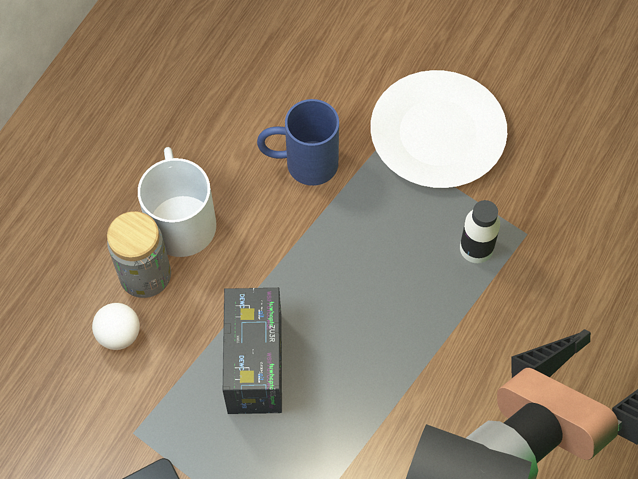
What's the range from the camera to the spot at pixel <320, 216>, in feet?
5.3 feet
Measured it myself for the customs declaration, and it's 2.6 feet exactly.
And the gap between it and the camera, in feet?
2.6 feet
